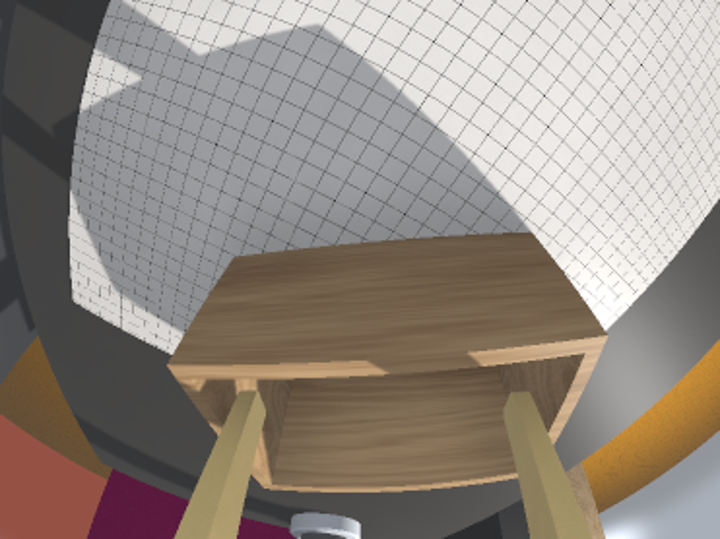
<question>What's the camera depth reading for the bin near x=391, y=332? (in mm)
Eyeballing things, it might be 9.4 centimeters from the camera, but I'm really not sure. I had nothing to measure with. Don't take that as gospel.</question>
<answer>92 millimeters.</answer>
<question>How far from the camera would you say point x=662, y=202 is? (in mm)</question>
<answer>I'd estimate 117 millimeters.</answer>
